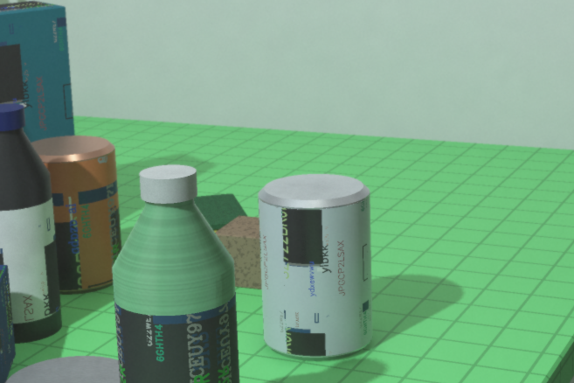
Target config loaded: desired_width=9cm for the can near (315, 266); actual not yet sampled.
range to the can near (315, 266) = 86cm
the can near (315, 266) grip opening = 7cm
